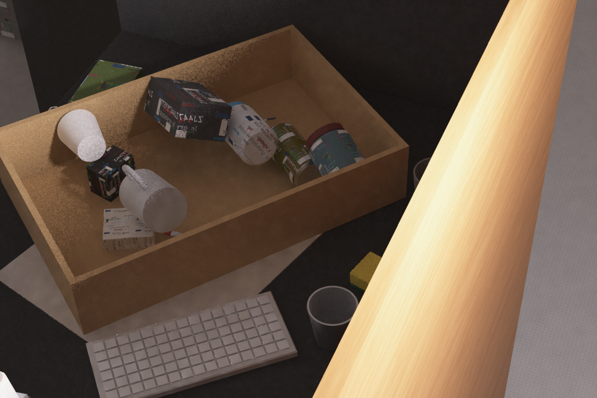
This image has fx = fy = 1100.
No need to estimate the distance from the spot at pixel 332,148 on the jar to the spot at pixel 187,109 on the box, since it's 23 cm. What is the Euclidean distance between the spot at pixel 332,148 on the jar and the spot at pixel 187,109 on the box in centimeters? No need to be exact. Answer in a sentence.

I get 23 cm.

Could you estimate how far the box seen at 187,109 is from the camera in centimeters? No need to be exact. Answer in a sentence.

That's 168 cm.

